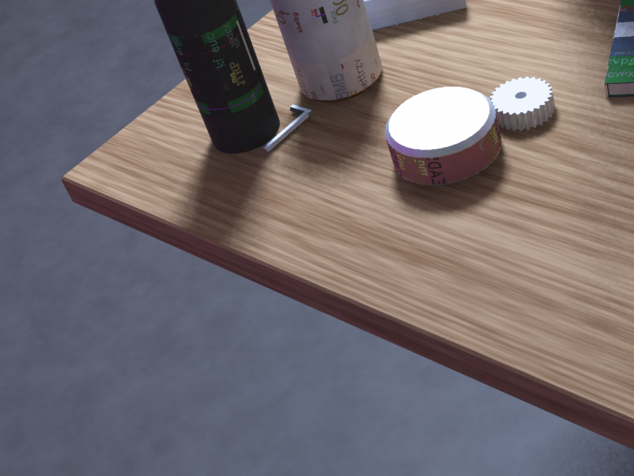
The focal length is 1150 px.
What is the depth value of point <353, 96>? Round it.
~0.97 m
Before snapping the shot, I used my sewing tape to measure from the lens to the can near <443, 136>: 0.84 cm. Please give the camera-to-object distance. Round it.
It looks closer to 0.84 m, so I'd double-check that 0.84 cm.
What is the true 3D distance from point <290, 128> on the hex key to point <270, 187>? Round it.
~0.07 m
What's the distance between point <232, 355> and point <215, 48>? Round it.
~0.97 m
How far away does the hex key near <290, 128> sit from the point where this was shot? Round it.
~0.95 m
